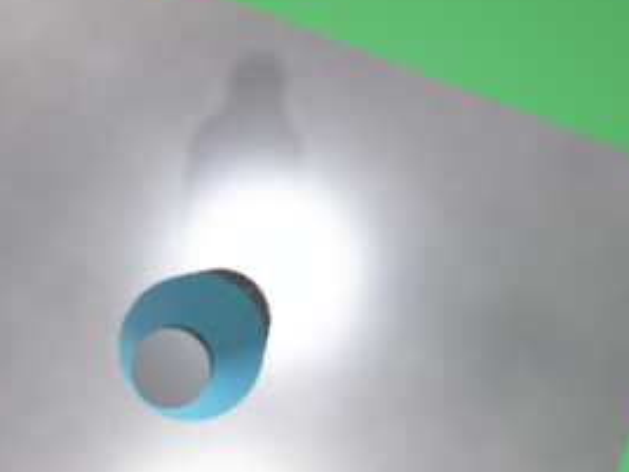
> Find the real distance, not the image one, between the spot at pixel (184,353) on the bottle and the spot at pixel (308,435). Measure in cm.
~21 centimeters
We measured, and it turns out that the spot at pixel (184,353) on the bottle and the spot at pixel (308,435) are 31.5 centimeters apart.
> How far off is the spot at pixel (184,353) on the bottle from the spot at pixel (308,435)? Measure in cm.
31.5 centimeters
